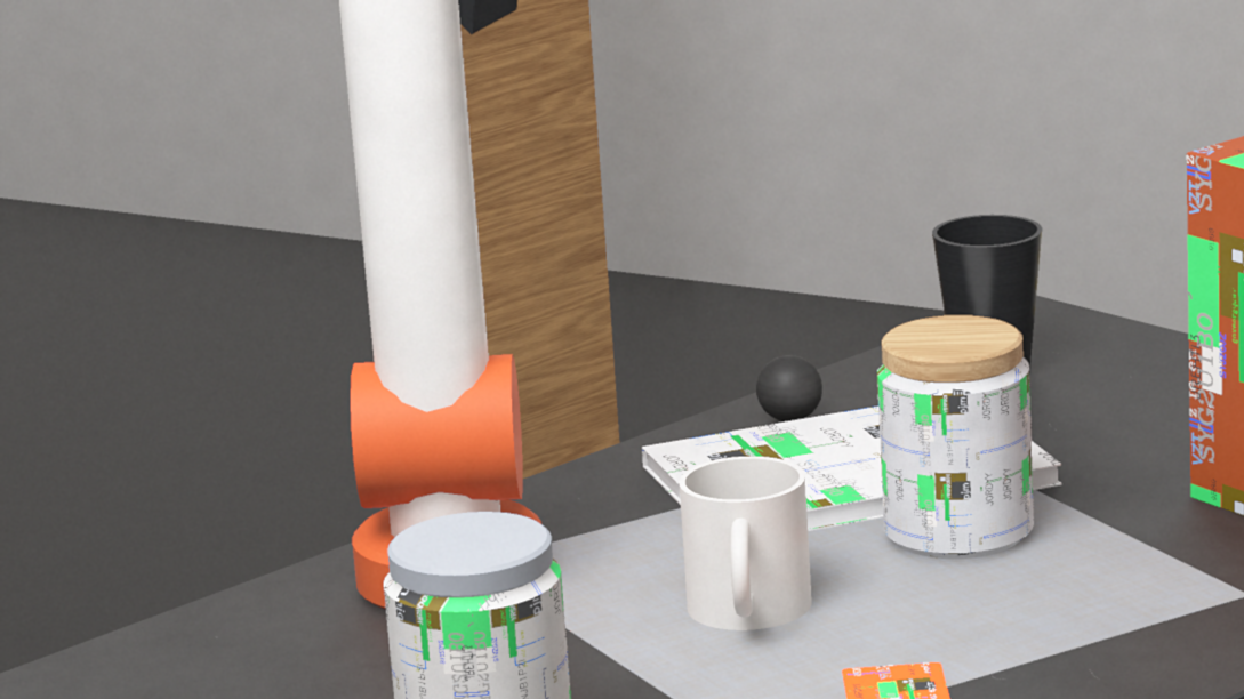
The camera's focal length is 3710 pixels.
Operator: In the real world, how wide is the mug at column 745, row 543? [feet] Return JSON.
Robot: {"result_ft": 0.2}
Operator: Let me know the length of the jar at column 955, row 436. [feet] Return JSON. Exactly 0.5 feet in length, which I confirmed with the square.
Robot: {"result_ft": 0.5}
